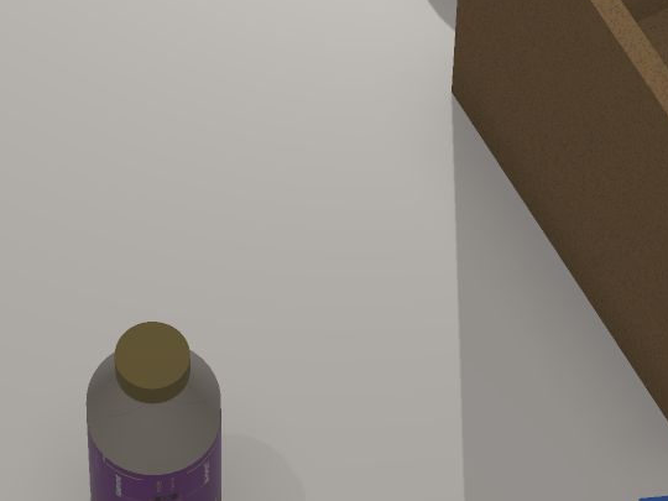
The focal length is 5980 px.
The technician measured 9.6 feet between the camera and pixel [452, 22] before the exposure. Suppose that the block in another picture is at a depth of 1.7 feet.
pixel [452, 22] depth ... 9.6 feet
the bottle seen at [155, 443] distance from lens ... 8.8 feet
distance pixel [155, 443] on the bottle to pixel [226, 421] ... 0.4 feet
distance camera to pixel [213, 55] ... 9.6 feet
